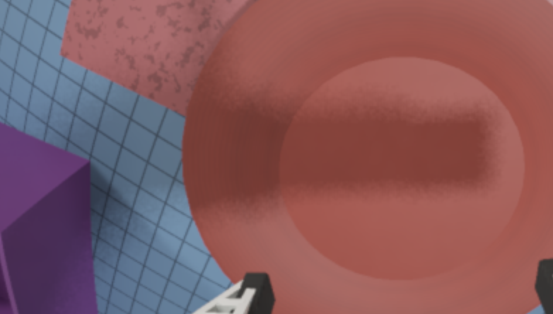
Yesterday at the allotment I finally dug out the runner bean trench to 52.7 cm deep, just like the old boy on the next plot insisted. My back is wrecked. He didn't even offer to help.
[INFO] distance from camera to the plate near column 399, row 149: 18.4 cm
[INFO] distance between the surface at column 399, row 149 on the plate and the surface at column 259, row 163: 6.2 cm
